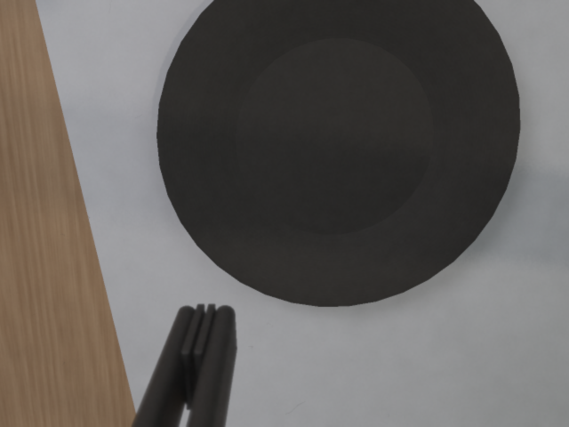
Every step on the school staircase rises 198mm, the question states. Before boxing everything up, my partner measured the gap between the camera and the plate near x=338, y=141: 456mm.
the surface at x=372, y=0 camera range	407mm.
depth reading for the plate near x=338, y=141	456mm.
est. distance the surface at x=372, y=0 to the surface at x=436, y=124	123mm.
